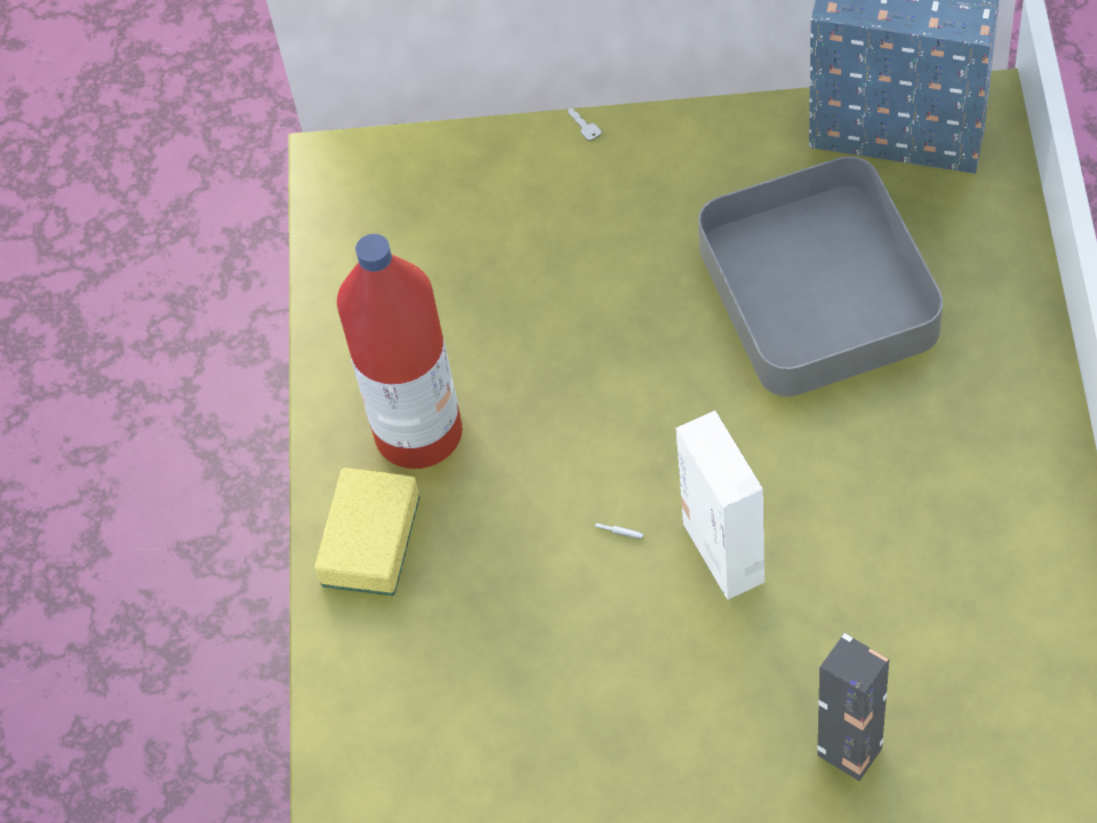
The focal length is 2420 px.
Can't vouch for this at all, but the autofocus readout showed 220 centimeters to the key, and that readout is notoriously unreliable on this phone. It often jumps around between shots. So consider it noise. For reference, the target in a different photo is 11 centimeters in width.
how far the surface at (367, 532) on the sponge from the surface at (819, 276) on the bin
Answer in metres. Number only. 0.54
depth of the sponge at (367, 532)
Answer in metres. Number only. 2.29
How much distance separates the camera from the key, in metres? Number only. 2.59
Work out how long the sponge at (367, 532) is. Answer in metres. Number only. 0.12
